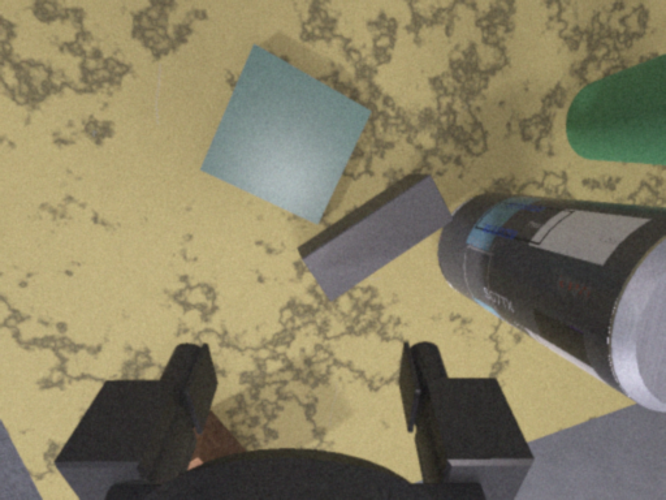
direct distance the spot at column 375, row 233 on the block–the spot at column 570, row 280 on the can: 8.6 cm
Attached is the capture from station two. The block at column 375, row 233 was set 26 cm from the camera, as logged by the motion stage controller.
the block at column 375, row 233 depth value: 26 cm
